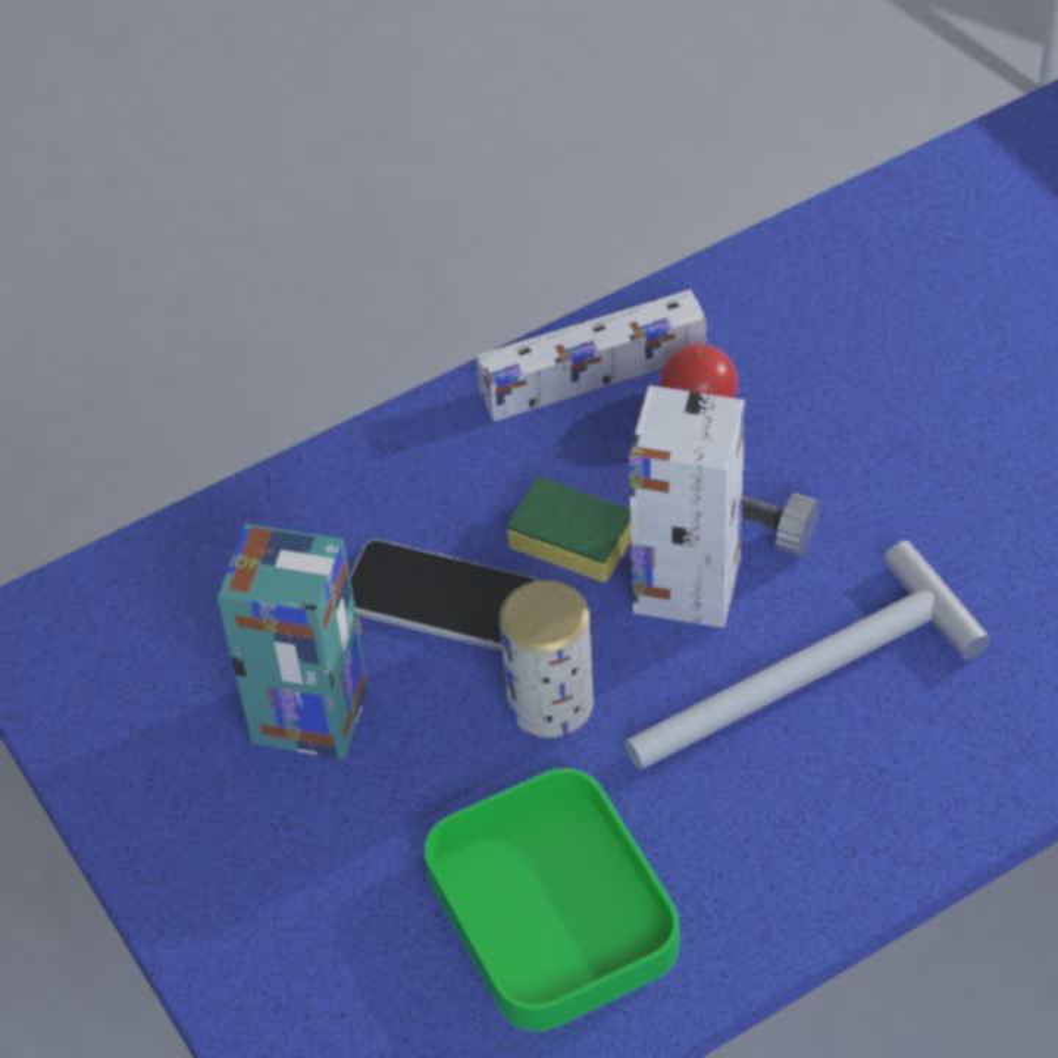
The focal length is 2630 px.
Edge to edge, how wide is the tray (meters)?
0.15 m.
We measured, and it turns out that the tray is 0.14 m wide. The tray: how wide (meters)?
0.14 m.
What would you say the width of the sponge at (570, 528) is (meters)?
0.06 m.
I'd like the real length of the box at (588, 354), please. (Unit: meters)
0.19 m.
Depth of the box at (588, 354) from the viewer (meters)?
2.05 m.
